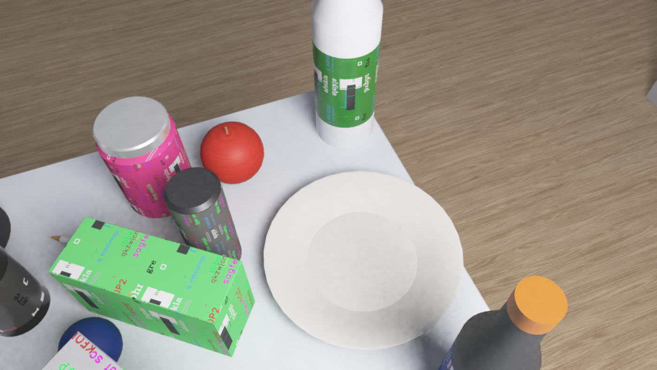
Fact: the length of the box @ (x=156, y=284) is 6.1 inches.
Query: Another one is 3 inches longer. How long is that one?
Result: 9.1 inches
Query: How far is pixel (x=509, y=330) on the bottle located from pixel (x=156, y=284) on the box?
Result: 9.7 inches
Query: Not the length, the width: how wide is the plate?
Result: 7 inches
